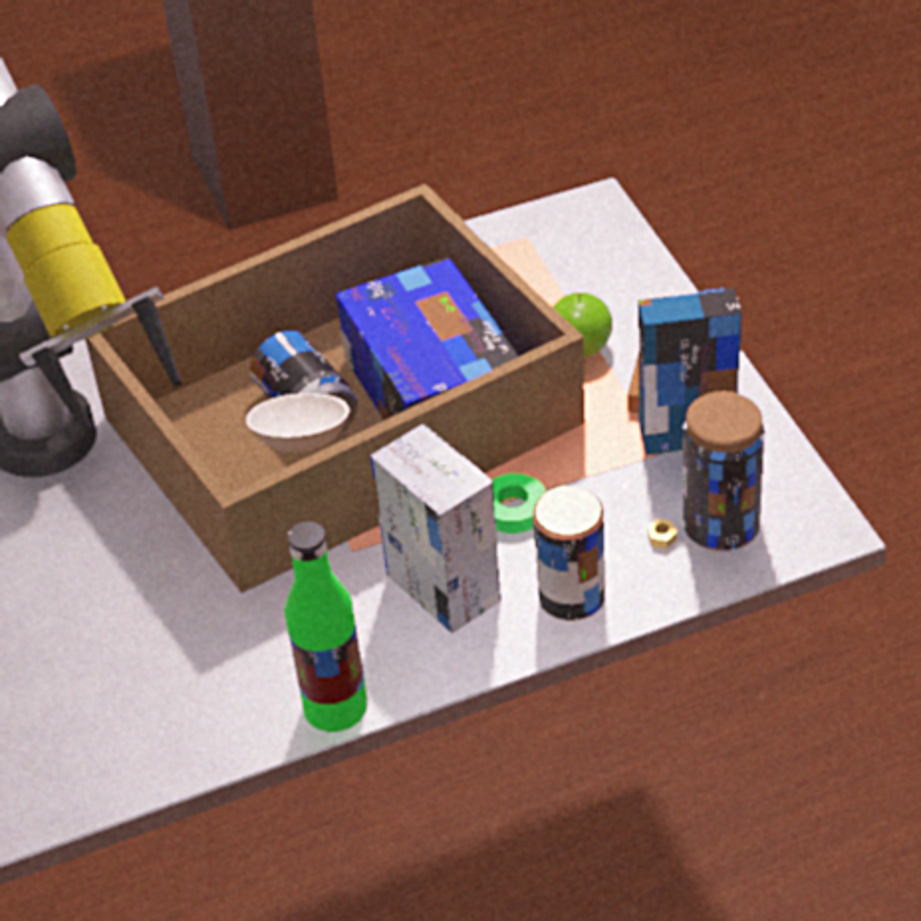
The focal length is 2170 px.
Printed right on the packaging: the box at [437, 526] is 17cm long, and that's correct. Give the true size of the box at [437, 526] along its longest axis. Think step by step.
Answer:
True span = 17.0 cm (your figure)
Answer: 17.0 cm
